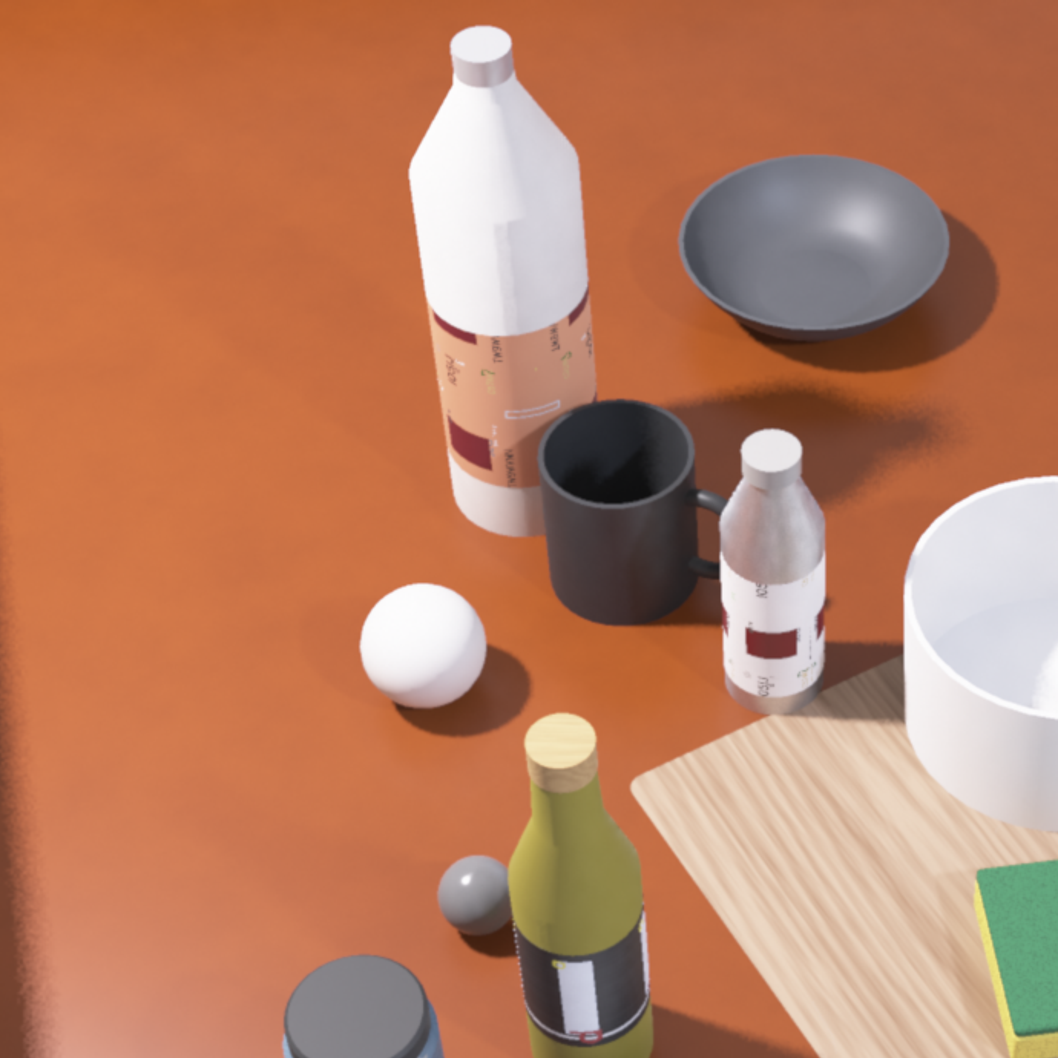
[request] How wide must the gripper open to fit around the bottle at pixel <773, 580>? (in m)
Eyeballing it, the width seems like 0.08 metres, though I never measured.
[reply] Probably around 0.05 metres.
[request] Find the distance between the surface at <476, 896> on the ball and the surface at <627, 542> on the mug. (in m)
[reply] roughly 0.22 metres
